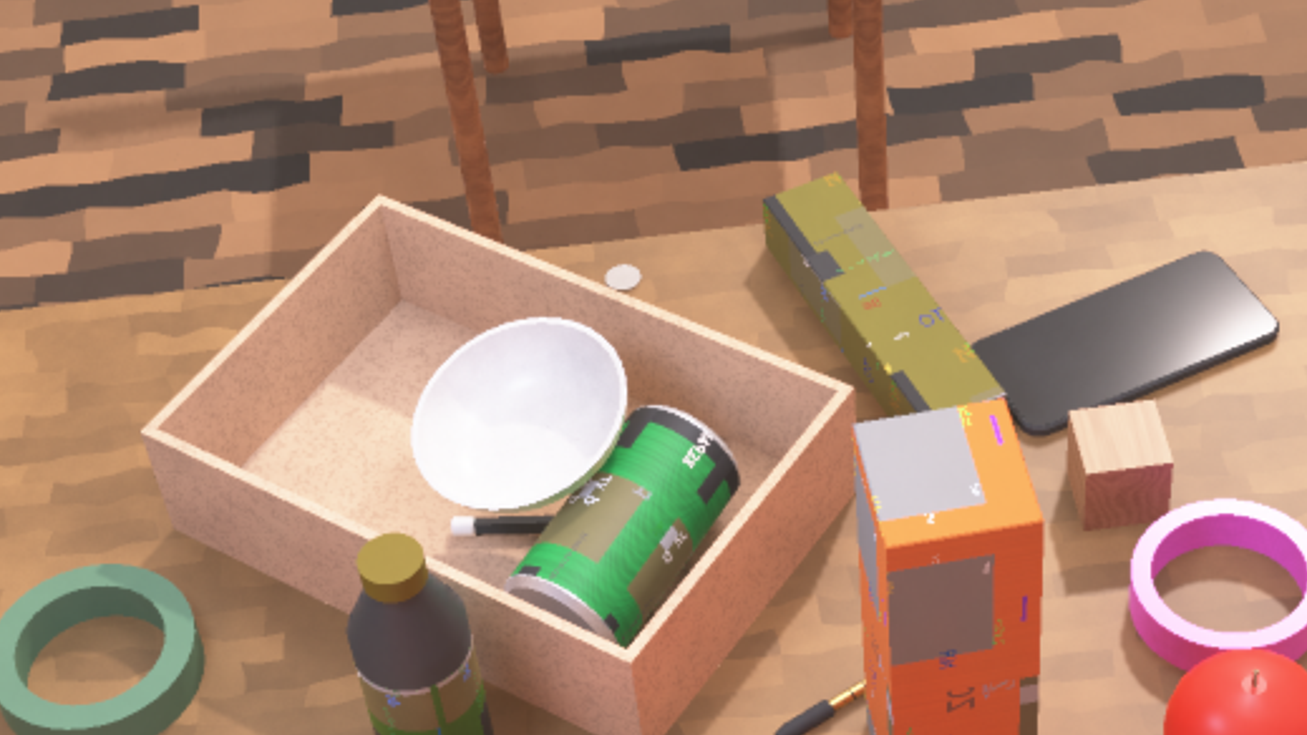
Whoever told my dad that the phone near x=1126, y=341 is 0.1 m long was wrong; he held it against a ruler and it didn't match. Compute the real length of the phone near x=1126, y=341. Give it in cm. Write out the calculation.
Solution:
Depth ≈ 144.8 cm
Edges: (1005, 391), (1250, 290)
Size in pixels = √((1250 - 1005)² + (391 - 290)²) = 265 px
Focal length ≈ 2720 px
Real size = depth × size in pixels / focal length = 144.8 × 265 / 2720 = 14.1 cm
